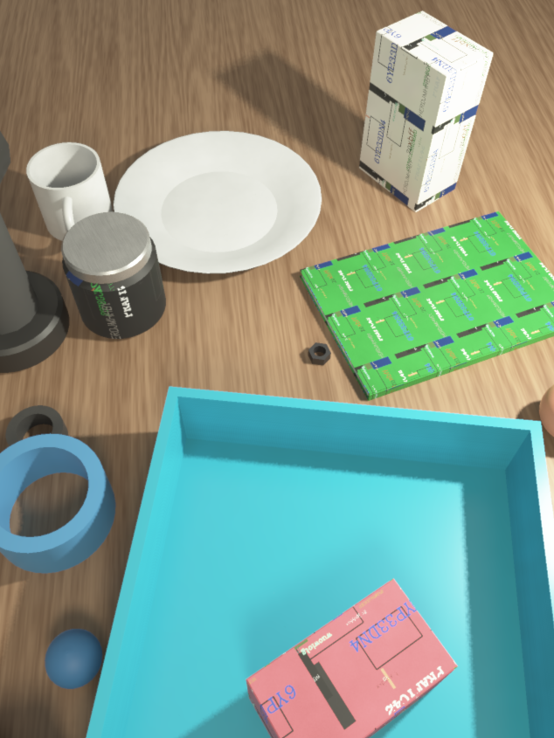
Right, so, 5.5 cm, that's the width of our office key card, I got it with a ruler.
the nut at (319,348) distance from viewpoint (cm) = 66.8
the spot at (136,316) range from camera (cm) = 65.4
